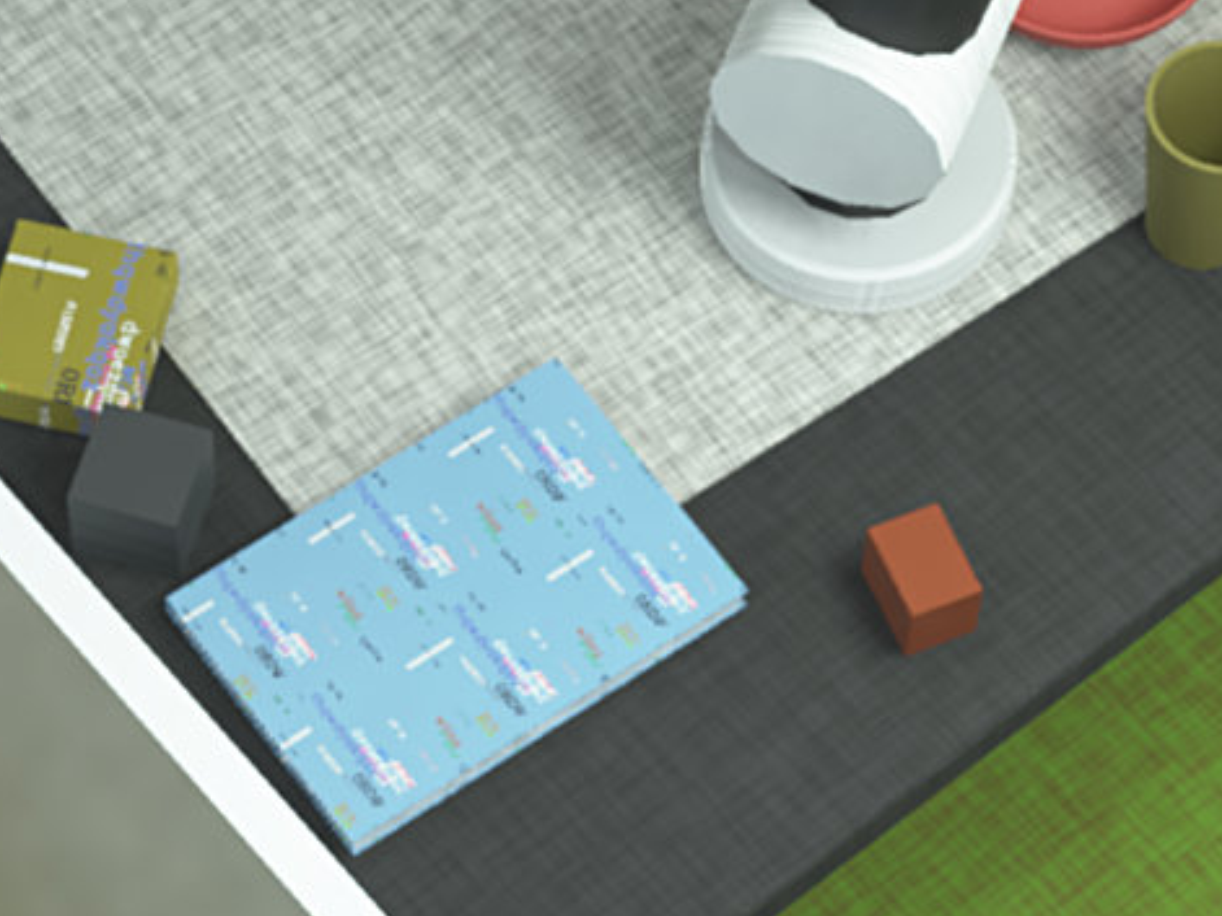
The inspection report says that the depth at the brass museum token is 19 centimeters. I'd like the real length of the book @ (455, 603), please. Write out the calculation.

Depth: about 255.6 cm
Edges: (258, 728), (652, 476)
Size in pixels = sqrt((652 - 258)^2 + (728 - 476)^2) = 468 px
Focal length: about 6020 px
Actual size = depth * size in pixels / focal length = 255.6 * 468 / 6020 = 19.9 cm
